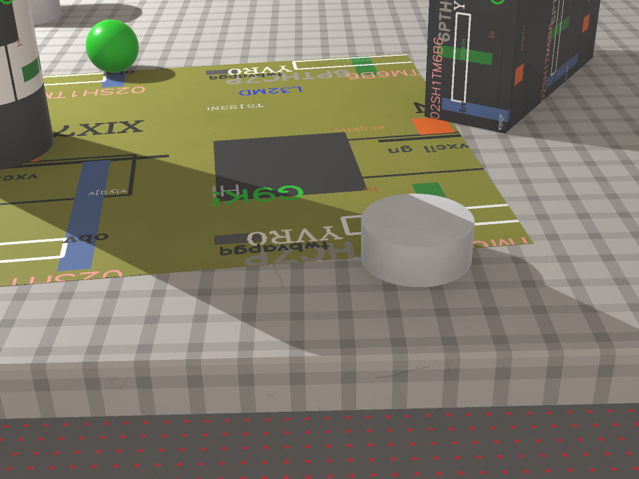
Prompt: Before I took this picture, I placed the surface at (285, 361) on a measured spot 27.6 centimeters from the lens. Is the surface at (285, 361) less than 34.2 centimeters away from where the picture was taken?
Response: yes

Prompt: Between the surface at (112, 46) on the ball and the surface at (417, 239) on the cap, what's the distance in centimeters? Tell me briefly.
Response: 25.7 centimeters

